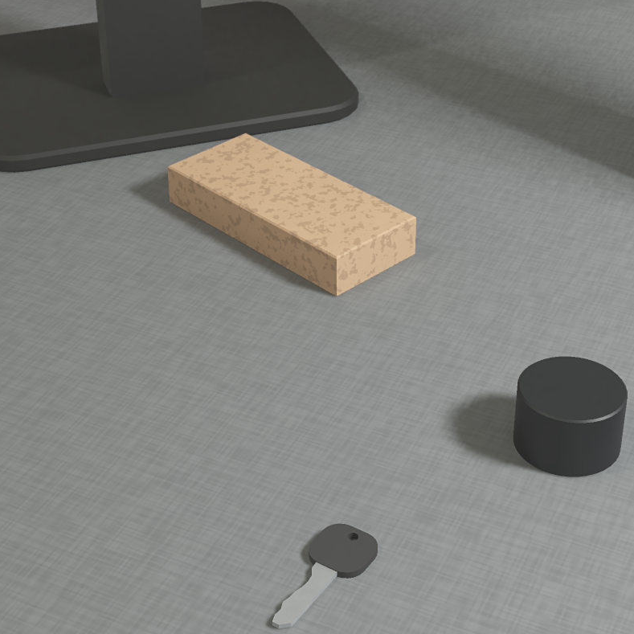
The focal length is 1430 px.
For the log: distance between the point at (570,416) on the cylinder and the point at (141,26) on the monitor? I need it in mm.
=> 373 millimetres
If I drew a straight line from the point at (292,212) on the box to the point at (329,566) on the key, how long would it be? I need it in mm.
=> 216 millimetres
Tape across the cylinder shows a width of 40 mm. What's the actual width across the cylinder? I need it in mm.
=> 40 millimetres
